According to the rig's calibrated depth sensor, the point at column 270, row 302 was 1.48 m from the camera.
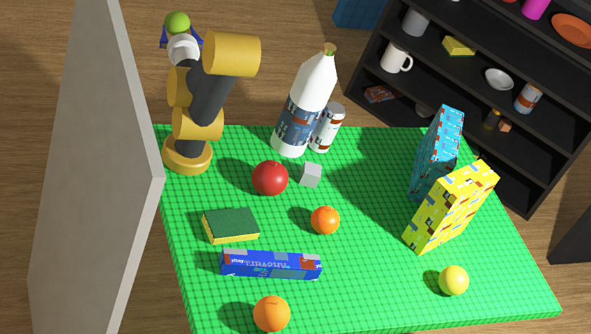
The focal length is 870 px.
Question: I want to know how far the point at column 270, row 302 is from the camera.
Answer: 1.48 m

